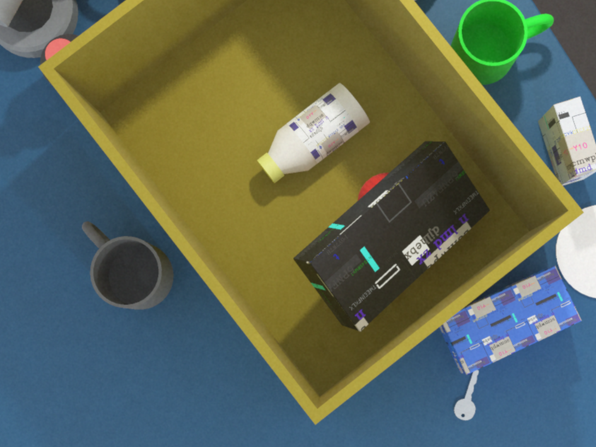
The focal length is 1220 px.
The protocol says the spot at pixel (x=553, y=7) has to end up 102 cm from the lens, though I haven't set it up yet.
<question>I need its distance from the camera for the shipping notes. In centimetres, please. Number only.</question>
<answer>203.9</answer>
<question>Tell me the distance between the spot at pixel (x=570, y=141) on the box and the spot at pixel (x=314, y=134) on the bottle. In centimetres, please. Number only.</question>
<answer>25.7</answer>
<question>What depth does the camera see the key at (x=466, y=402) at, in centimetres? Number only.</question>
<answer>127.2</answer>
